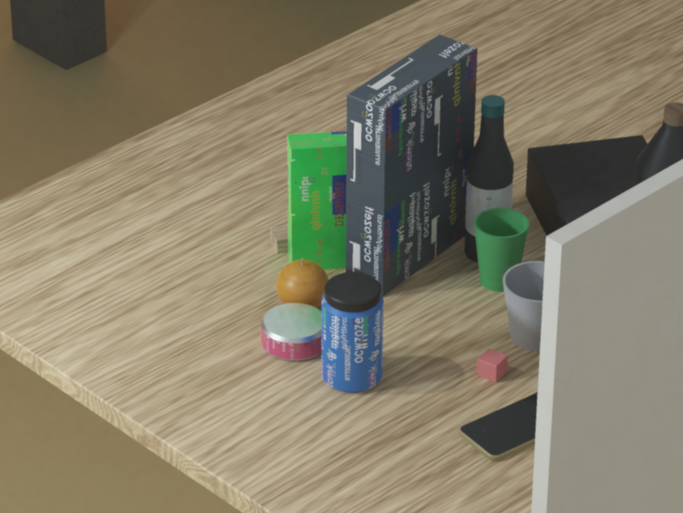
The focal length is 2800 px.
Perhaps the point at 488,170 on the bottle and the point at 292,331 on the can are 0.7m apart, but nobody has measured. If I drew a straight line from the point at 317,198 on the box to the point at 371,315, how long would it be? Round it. Roughly 0.3m in a straight line.
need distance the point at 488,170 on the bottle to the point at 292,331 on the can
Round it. Approximately 0.3m.
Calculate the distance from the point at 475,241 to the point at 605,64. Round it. ~0.6m
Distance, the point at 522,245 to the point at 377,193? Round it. Roughly 0.2m.
